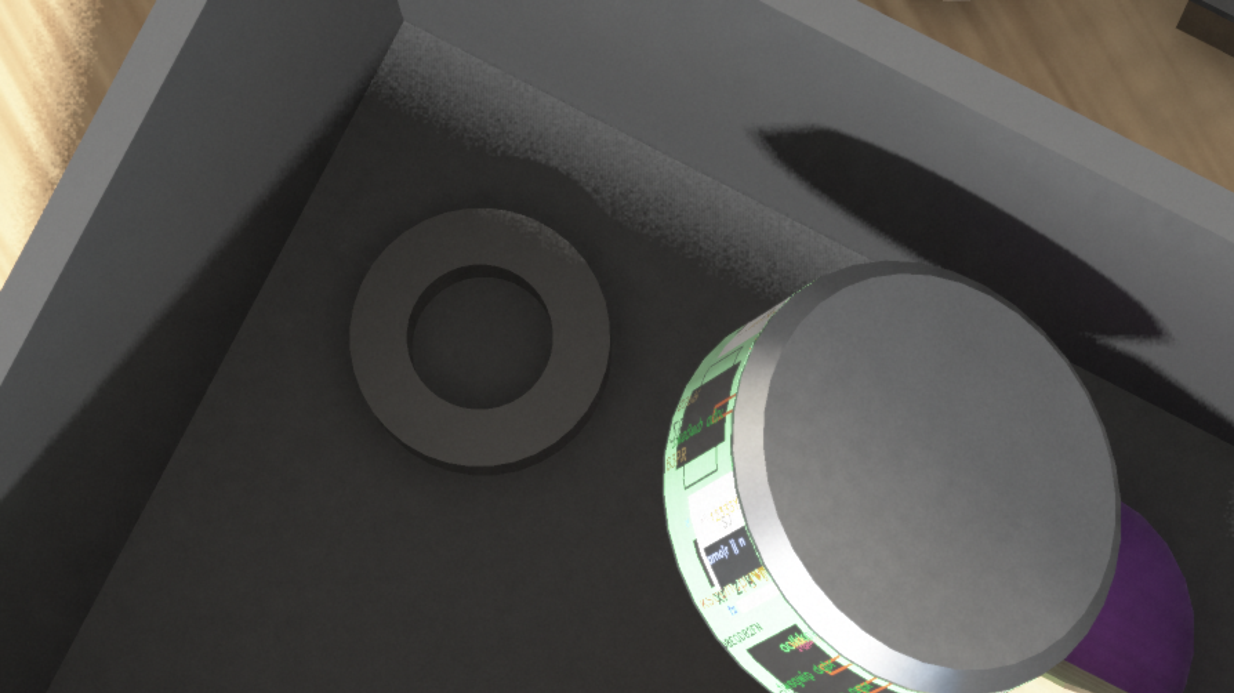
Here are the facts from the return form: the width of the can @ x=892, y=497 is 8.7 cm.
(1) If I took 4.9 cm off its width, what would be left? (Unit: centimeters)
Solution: 3.8 cm.
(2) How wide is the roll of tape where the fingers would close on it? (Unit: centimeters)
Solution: 5.7 cm.
